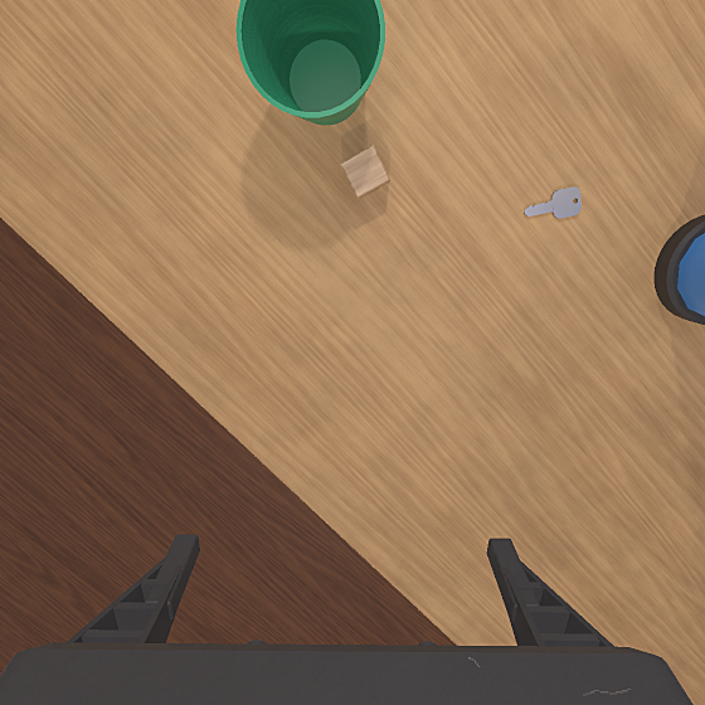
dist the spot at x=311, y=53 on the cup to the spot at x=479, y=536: 17.9 inches
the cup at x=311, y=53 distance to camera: 13.4 inches
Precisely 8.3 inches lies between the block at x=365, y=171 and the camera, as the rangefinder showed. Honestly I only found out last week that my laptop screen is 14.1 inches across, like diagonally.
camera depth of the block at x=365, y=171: 8.3 inches
